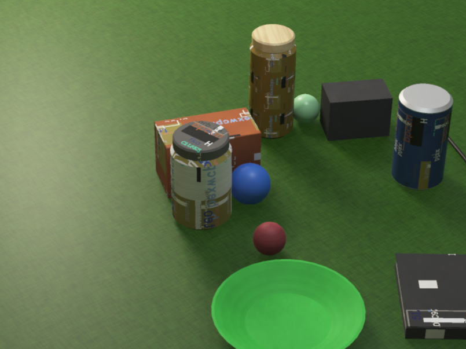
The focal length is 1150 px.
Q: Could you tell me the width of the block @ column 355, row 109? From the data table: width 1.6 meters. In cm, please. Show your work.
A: 1.6 meters can't be right, so I'll go by the picture.
Depth ~ 153.1 cm
Edges: (320, 112), (391, 107)
Size in pixels = sqrt((391 - 320)**2 + (112 - 107)**2) = 71 px
True size = depth * size in pixels / focal length = 153.1 * 71 / 1150 = 9.5 cm
